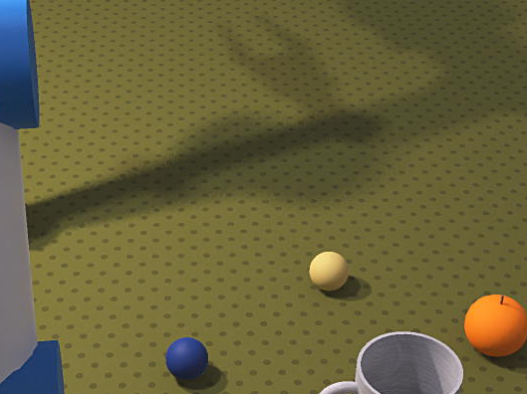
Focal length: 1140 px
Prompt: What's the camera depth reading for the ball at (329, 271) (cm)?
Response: Estimated at 113.6 cm.

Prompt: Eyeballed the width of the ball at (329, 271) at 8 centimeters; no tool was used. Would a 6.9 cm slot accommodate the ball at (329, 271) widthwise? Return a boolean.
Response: true

